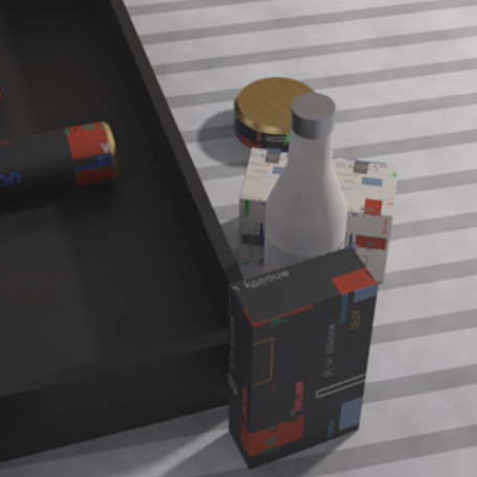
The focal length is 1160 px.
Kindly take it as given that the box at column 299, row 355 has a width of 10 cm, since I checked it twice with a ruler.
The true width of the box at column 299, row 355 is 10 cm.
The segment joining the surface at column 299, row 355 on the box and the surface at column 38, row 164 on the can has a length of 36.1 cm.
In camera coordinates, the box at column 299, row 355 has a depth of 79.7 cm.
